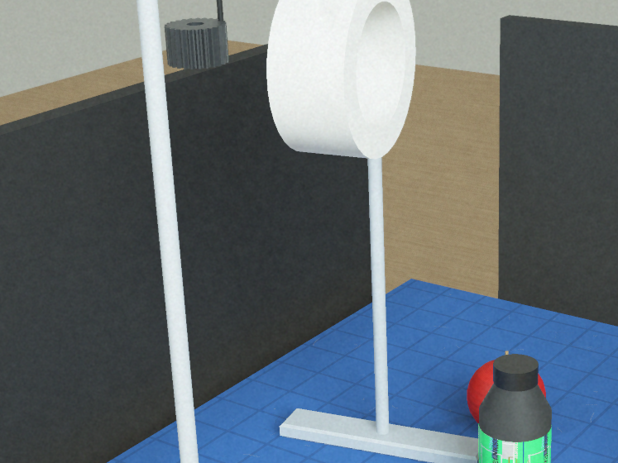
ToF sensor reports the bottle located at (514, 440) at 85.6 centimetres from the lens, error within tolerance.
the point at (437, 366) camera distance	111.7 centimetres
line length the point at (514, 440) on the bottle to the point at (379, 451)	15.2 centimetres
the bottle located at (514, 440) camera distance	85.6 centimetres
